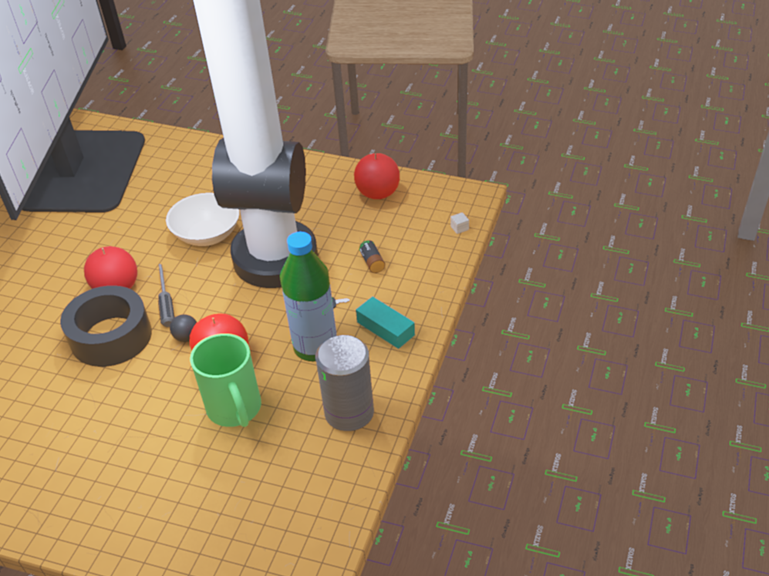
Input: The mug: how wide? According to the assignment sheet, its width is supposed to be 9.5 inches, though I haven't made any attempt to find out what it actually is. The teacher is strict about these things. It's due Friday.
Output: 2.8 inches
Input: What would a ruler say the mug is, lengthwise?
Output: 4.8 inches
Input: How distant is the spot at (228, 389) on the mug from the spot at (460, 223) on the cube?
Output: 19.3 inches
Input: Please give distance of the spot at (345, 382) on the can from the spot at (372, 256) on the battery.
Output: 12.8 inches
